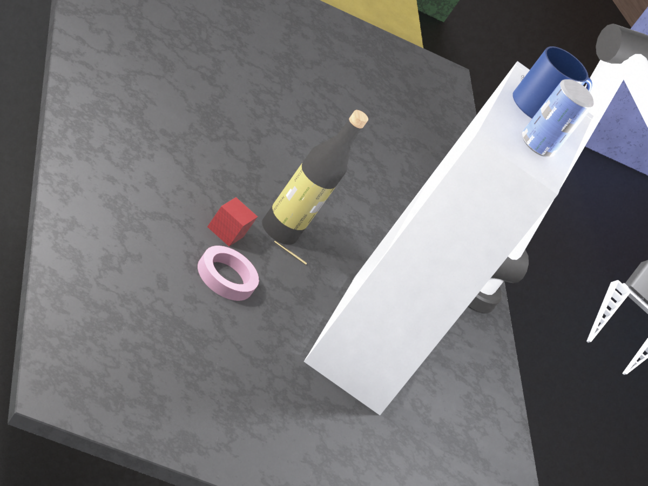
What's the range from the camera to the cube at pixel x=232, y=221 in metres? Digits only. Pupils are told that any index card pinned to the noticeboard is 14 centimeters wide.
3.82
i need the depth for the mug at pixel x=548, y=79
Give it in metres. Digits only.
3.52
